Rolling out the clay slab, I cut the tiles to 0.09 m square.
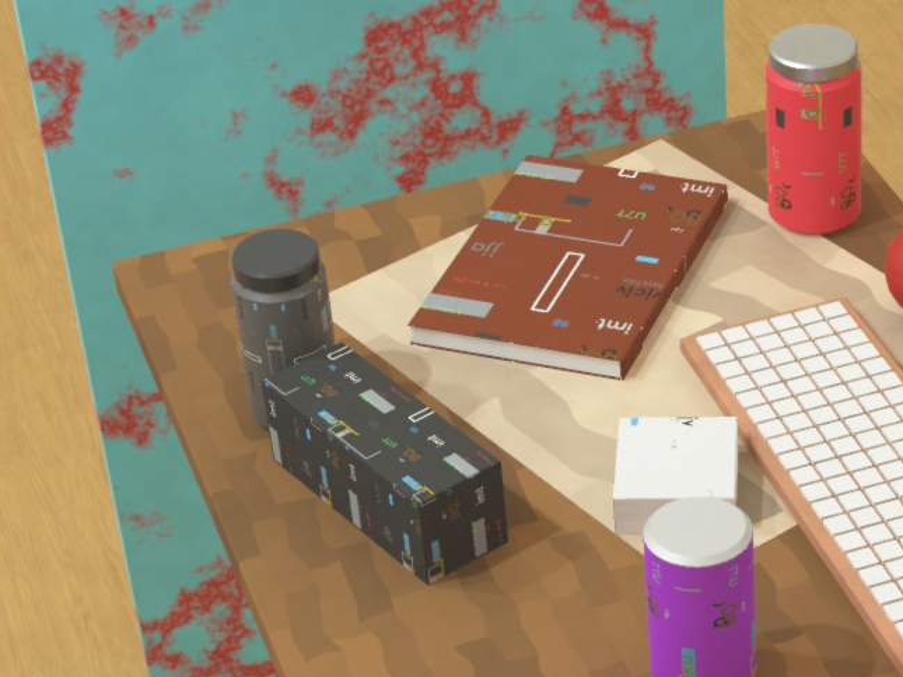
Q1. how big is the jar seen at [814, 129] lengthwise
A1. It's about 0.16 m long.

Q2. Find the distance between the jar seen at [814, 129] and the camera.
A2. The camera is 2.14 m from the jar seen at [814, 129].

